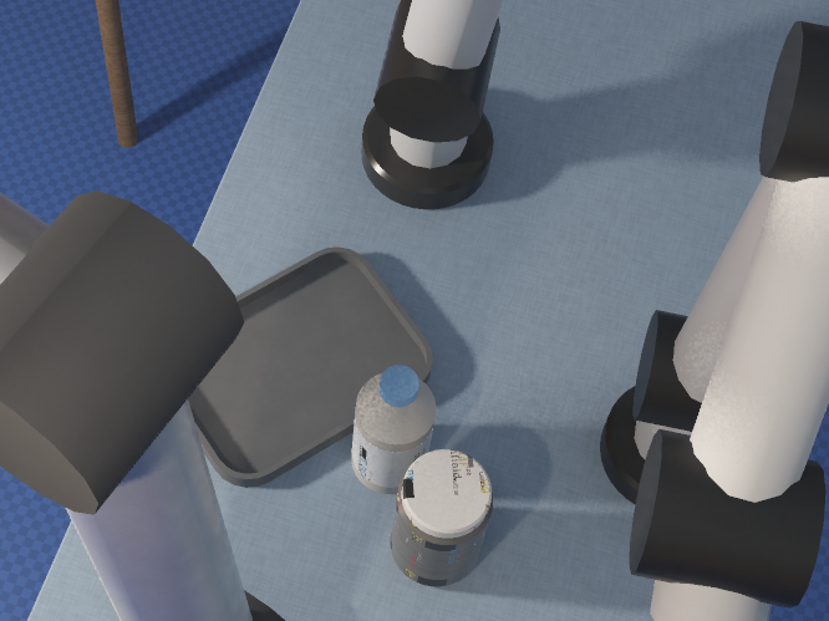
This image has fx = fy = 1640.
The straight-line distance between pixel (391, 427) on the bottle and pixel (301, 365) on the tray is 0.17 metres.
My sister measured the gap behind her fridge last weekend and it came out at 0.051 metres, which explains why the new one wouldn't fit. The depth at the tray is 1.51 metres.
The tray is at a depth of 1.51 metres.
